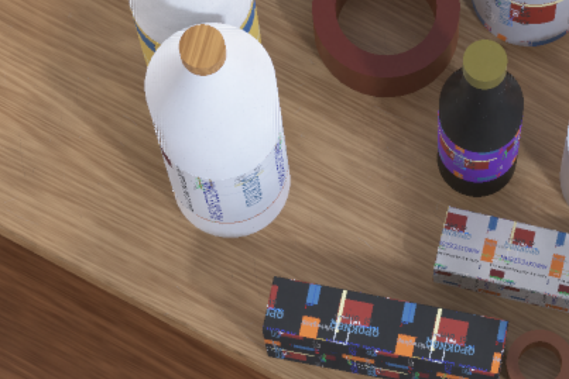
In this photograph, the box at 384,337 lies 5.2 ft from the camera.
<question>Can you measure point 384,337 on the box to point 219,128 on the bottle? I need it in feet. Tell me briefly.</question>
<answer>0.6 ft</answer>
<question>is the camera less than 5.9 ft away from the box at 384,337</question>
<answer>yes</answer>
